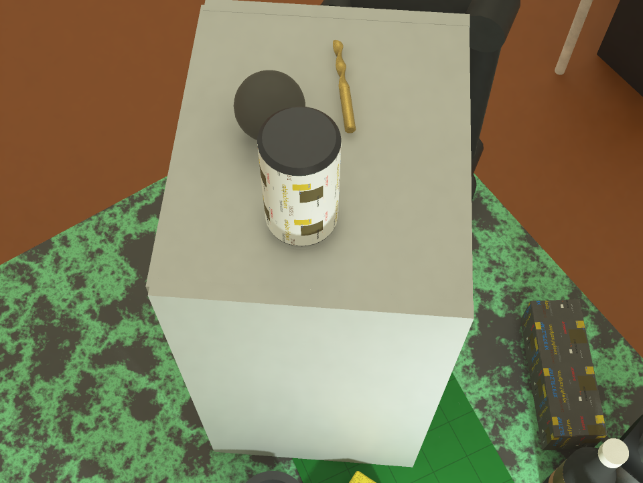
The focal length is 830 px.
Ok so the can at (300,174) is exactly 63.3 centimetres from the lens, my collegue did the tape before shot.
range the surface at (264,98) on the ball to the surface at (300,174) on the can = 13.3 centimetres
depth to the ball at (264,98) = 73.7 centimetres
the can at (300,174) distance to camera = 63.3 centimetres
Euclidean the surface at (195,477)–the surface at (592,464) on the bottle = 53 centimetres
